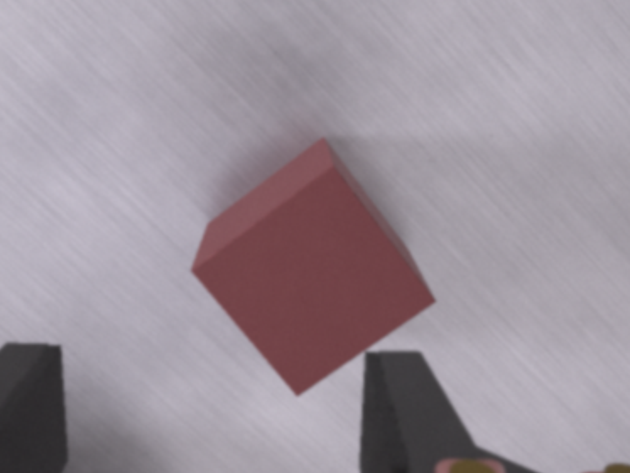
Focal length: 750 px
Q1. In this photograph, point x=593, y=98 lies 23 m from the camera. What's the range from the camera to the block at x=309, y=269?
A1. 19 cm

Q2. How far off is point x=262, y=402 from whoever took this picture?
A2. 25 cm

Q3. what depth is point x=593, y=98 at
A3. That 23 m doesn't fit this picture. I'd estimate 23 cm.

